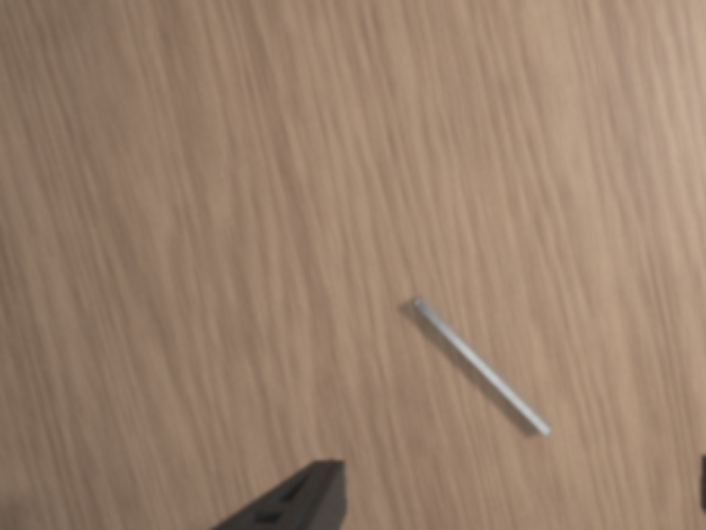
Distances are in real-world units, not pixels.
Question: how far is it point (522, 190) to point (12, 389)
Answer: 212 millimeters.

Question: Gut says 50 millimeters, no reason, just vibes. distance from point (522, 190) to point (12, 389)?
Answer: 212 millimeters.

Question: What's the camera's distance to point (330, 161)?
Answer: 195 millimeters.

